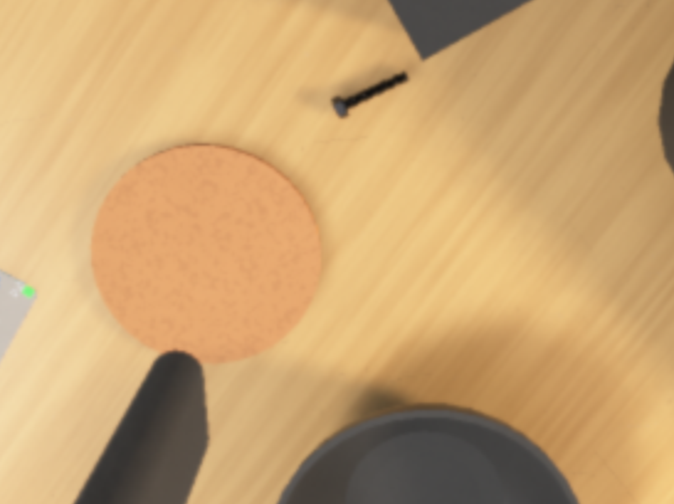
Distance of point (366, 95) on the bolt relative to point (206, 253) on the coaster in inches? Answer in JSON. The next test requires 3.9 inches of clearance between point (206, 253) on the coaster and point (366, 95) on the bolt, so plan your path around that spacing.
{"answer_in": 3.5}
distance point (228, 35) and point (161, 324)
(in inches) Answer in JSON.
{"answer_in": 4.7}
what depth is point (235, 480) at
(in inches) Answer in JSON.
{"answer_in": 17.6}
